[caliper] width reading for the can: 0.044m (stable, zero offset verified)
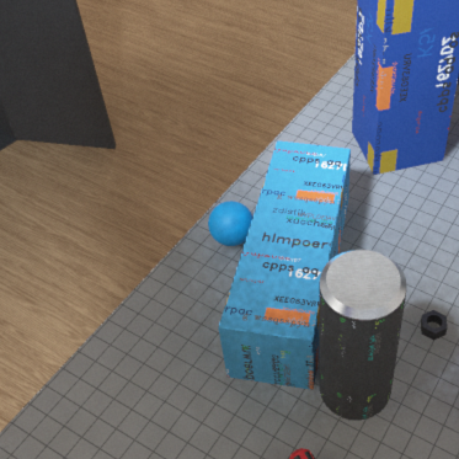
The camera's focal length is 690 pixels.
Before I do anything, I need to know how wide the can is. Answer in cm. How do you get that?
True span: about 4.4 cm (given)
Answer: 4.4 cm
